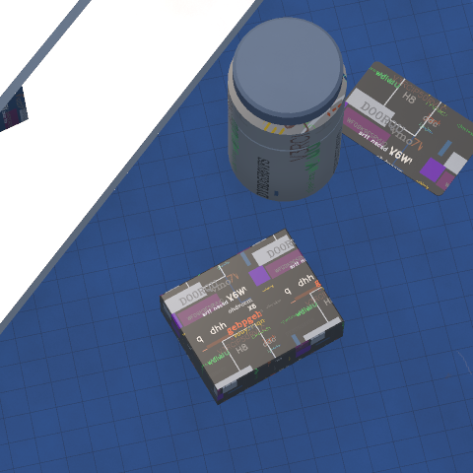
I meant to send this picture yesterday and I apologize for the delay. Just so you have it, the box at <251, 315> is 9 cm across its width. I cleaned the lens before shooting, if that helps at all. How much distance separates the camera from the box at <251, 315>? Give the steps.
True span = 9.0 cm (from the question)
Opposite edges: (185, 352), (317, 279)
Apparent span = √((317 − 185)² + (352 − 279)²) = 151 px
Focal length ≈ 2460 px
Distance from the camera = focal length × true span / apparent span = 2460 × 9.0 / 151 = 146.6 cm
